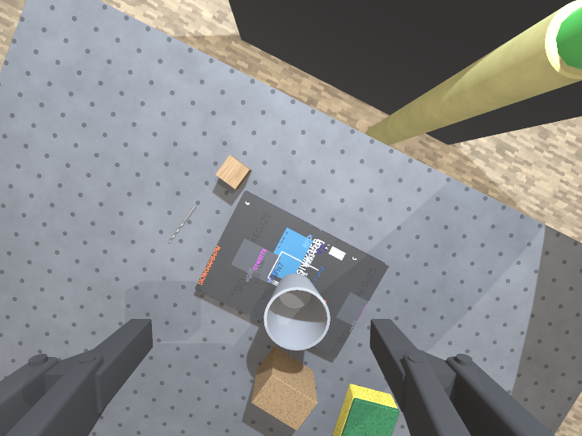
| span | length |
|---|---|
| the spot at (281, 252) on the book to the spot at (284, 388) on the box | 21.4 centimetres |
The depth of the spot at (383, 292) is 57.3 centimetres.
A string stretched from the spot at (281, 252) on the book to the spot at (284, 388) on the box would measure 21.4 centimetres.
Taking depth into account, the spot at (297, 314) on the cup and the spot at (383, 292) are 16.6 centimetres apart.
